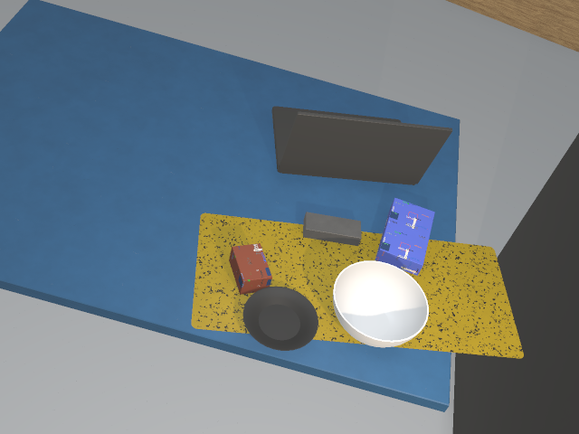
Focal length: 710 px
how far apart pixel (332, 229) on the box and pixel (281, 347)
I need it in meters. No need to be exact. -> Looks like 0.3m.
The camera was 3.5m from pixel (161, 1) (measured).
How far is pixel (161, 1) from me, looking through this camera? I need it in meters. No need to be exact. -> That's given as 3.5m.
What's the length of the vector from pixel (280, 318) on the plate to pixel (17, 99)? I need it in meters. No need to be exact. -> 0.8m
